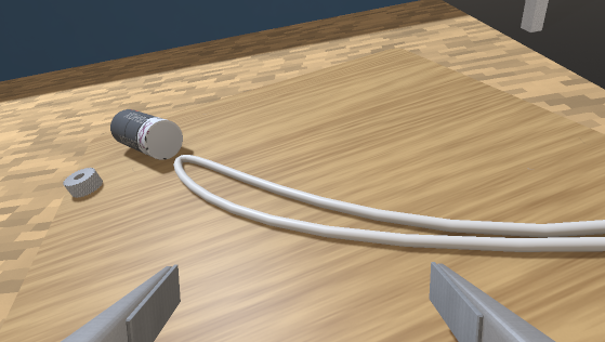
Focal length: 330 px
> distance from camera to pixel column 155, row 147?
Roughly 26.7 cm from the viewpoint.
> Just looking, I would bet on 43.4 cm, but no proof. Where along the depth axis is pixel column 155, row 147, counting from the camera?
About 26.7 cm.
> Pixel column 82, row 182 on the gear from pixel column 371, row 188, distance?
~21.4 cm
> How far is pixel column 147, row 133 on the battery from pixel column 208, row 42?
I'd say 39.6 cm.
